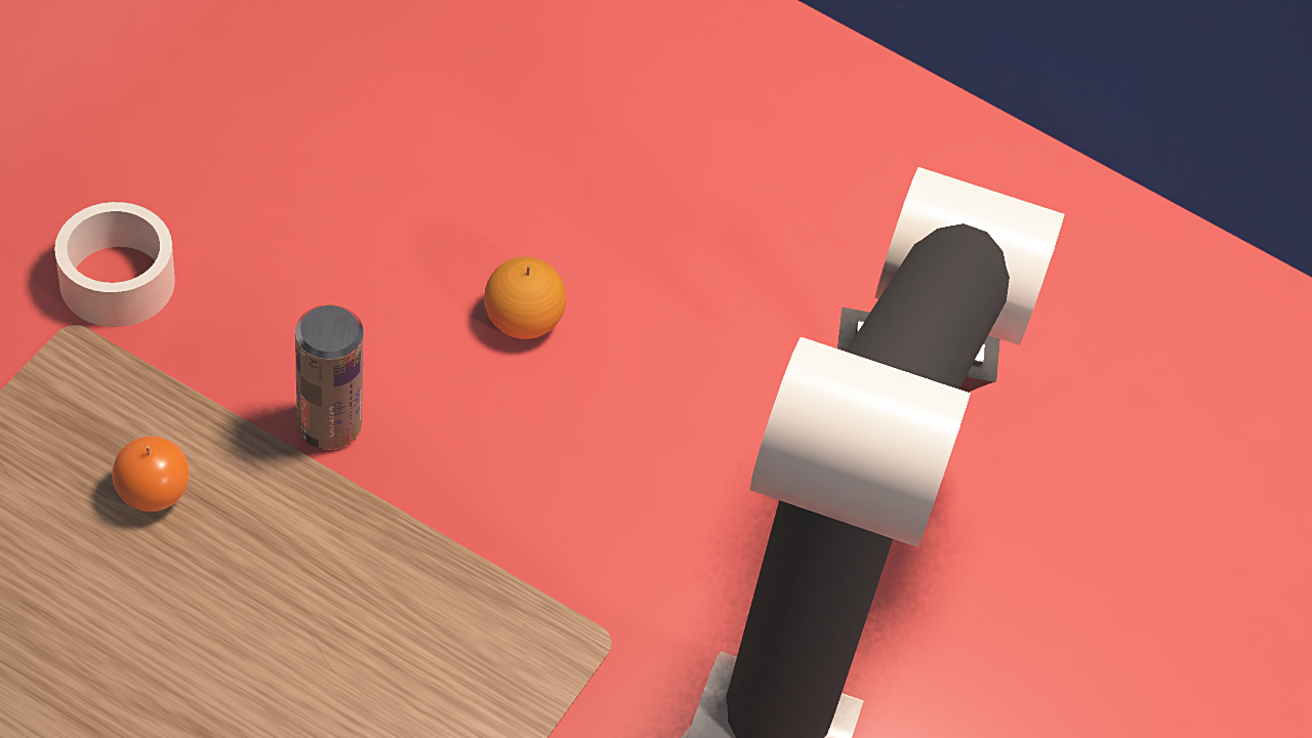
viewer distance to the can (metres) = 2.01
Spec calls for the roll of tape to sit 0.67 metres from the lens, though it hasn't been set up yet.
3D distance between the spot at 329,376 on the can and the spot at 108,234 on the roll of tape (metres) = 0.3
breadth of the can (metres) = 0.05
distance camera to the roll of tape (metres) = 2.18
